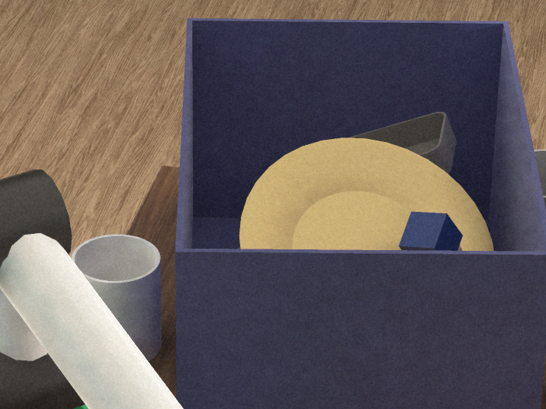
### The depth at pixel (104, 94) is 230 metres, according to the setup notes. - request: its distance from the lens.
That 230 metres doesn't fit this picture. I'd estimate 3.74 metres.

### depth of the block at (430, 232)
Approx. 1.99 metres.

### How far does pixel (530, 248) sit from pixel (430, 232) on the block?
Approx. 0.09 metres.

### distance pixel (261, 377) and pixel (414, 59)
Approx. 0.43 metres.

